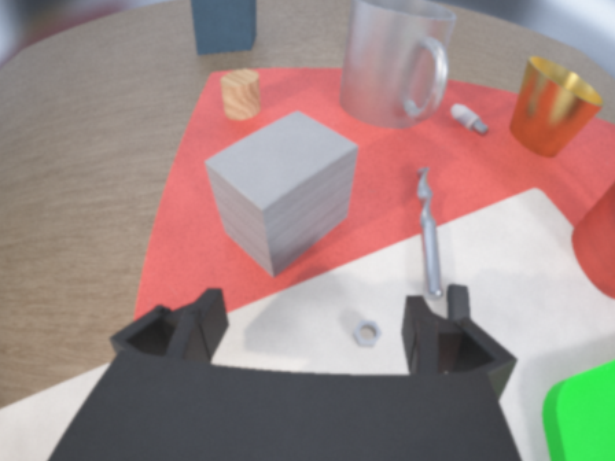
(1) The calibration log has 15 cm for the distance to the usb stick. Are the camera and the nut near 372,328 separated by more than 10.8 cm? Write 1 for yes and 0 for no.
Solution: 1
